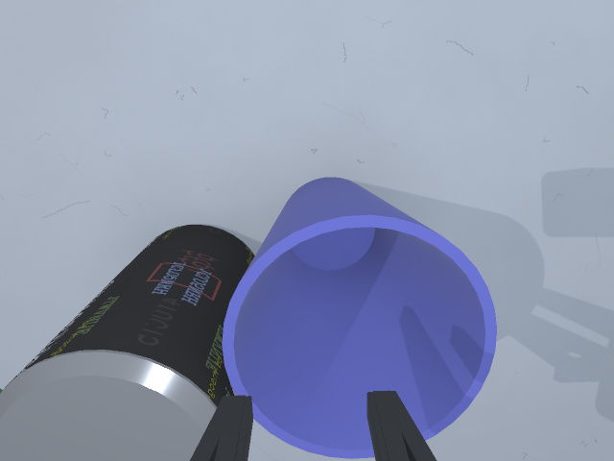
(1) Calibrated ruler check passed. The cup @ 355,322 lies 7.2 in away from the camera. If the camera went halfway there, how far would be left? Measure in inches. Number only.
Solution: 3.6
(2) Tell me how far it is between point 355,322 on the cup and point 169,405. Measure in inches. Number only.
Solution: 3.6
